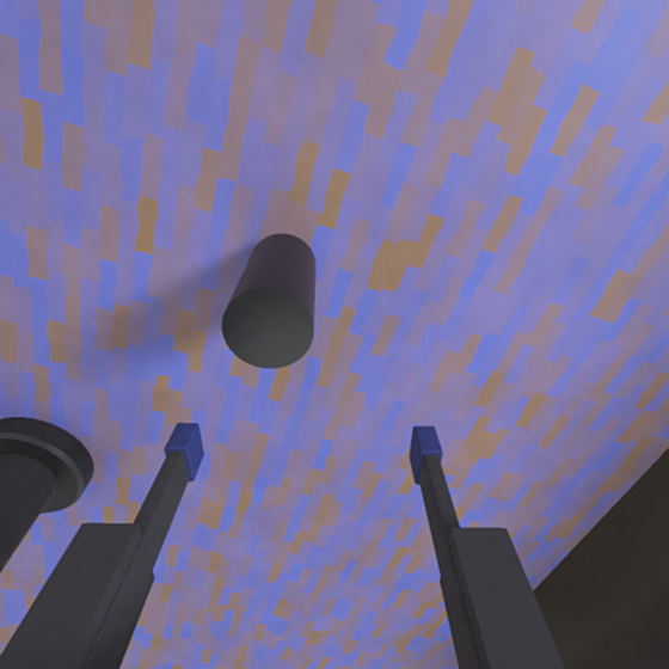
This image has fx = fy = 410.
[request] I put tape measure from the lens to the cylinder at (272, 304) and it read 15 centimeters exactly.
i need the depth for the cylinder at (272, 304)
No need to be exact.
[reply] 15 centimeters
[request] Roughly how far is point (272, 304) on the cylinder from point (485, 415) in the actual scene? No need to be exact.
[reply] 19 centimeters
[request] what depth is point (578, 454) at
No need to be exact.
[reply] 29 centimeters
